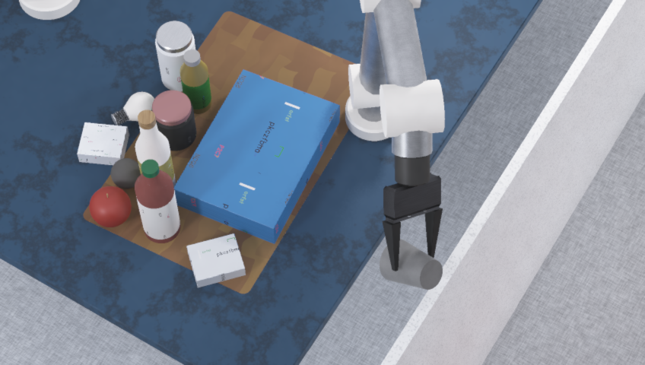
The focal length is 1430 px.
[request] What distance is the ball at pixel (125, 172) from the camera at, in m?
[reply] 2.6 m
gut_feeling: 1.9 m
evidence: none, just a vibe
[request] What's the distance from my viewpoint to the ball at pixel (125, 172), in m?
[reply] 2.6 m
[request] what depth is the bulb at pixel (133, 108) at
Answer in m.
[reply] 2.68 m
